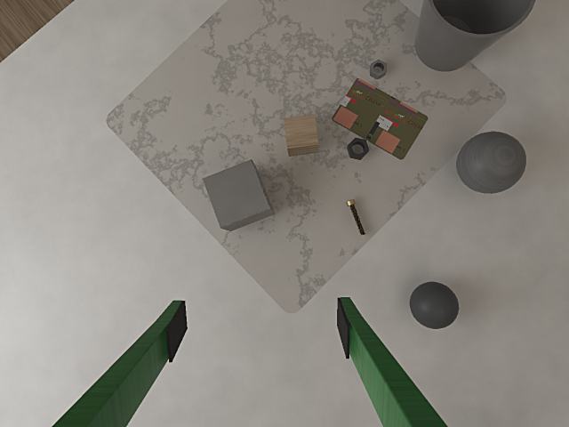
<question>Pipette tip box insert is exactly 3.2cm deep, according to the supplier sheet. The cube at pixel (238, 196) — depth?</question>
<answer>Around 34.5cm.</answer>
